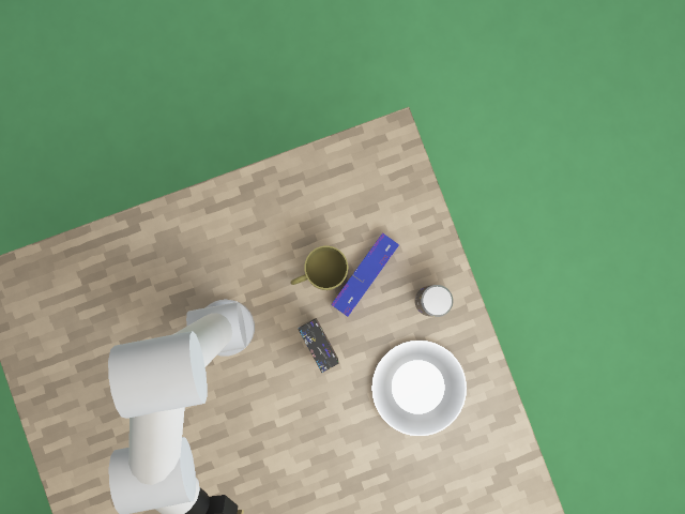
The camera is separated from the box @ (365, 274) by 161.1 centimetres.
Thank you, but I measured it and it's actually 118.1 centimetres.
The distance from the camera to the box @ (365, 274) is 118.1 centimetres.
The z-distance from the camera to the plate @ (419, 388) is 119.5 centimetres.
